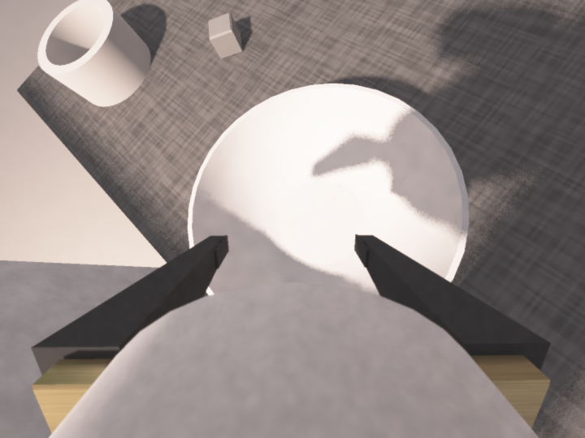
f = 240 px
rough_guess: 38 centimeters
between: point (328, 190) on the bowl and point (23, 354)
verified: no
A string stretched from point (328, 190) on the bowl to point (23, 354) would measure 51.5 centimeters.
